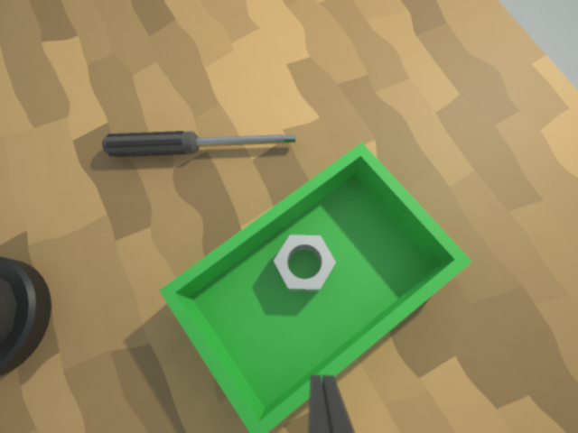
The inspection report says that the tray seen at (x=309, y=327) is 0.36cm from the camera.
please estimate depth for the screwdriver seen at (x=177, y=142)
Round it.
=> 29cm
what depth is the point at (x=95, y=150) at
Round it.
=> 32cm
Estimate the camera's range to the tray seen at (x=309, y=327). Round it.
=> 0.36cm can't be right. It looks like about 27cm.
